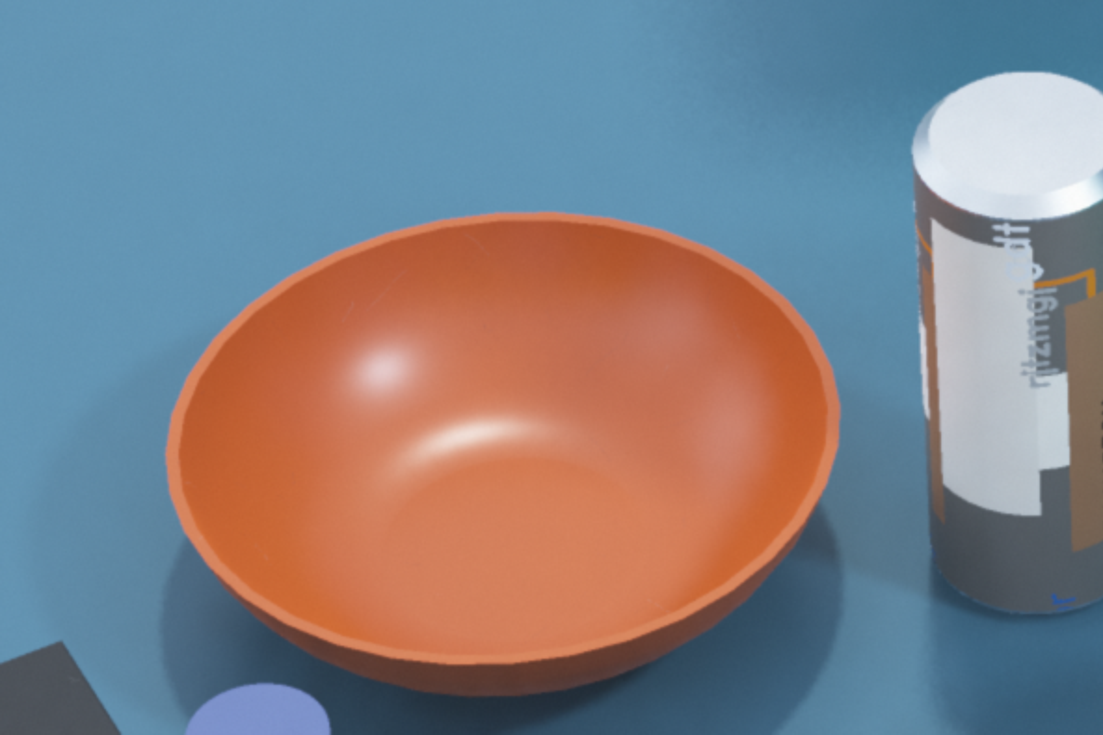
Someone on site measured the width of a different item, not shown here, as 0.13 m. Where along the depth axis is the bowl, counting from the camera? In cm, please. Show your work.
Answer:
Actual span ≈ 16.1 cm
Endpoints: (166, 454), (834, 454)
Apparent span = 834 - 166 = 668 px
Focal length ≈ 7140 px
Distance = focal length × actual span / apparent span = 7140 × 16.1 / 668 = 172.1 cm
